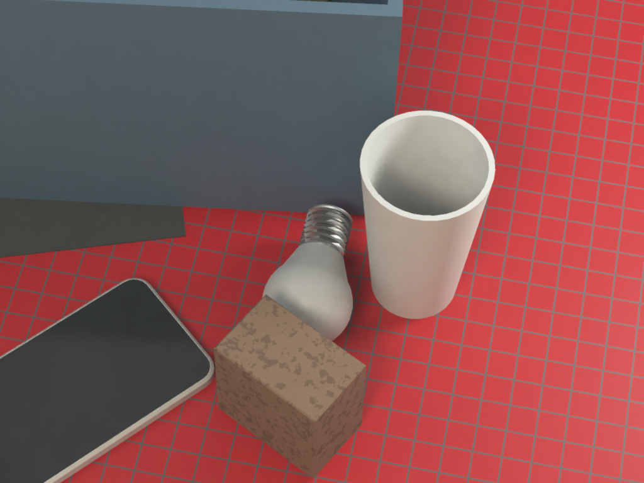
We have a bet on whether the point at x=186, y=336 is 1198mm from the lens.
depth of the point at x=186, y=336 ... 874mm.
